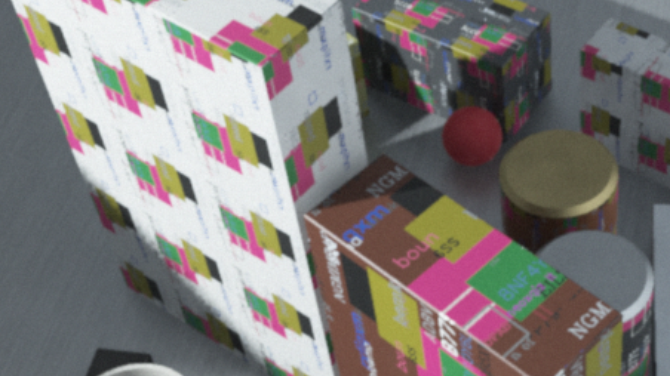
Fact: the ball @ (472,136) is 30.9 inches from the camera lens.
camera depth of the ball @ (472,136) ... 30.9 inches
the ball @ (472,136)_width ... 1.3 inches
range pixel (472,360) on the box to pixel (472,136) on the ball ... 10.1 inches
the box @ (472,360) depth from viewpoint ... 21.8 inches
